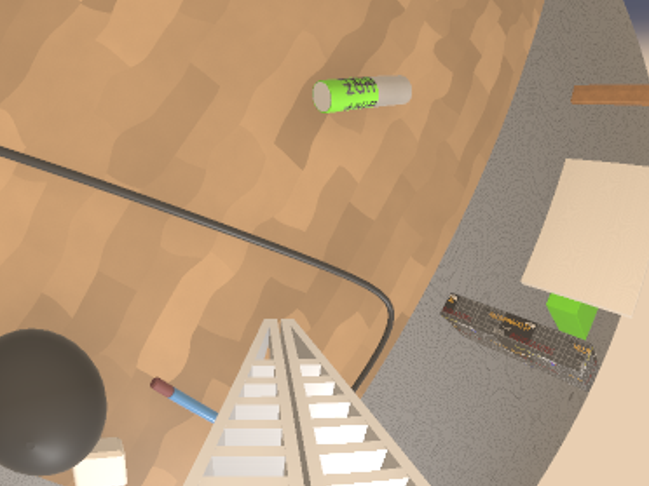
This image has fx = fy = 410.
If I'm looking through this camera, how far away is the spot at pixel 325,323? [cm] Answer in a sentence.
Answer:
The camera sees the spot at pixel 325,323 at a depth of 28.3 centimetres.
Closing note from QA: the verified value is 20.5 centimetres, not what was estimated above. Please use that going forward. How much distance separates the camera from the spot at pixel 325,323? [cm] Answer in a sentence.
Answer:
Along the camera's viewing axis, the spot at pixel 325,323 is 20.5 centimetres out.
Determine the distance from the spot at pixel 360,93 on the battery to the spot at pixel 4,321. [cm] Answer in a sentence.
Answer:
Between the spot at pixel 360,93 on the battery and the spot at pixel 4,321, the distance is 17.9 centimetres.
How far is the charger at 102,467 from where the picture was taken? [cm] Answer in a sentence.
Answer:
Relative to the camera, the charger at 102,467 sits at a depth of 13.6 centimetres.
